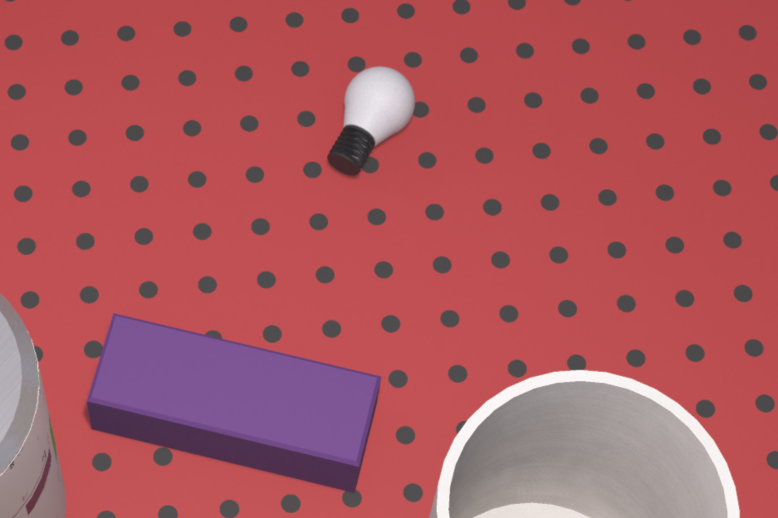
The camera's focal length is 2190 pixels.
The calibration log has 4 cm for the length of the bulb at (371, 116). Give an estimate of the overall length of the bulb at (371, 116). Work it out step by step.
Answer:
Real size = 4.0 cm (from the question)
No estimate is needed, so the answer is 4.0 cm.
